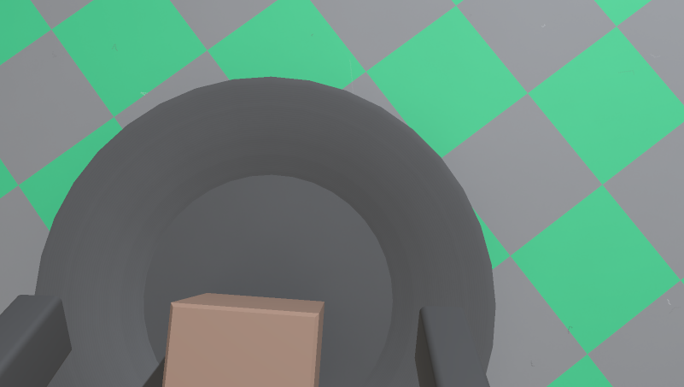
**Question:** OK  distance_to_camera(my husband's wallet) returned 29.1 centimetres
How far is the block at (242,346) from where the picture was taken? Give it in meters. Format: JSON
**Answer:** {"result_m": 0.192}

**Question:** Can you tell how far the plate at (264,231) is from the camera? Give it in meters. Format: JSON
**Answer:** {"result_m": 0.25}

